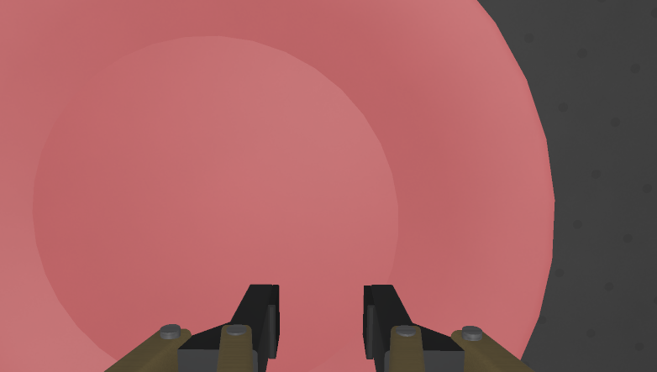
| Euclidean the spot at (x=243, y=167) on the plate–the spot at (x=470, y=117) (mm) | 87 |
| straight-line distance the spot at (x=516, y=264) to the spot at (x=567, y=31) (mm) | 88 |
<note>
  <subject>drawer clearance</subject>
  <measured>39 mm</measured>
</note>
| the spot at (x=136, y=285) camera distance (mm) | 225 |
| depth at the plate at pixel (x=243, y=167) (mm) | 215 |
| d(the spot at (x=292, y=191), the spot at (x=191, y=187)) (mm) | 39 |
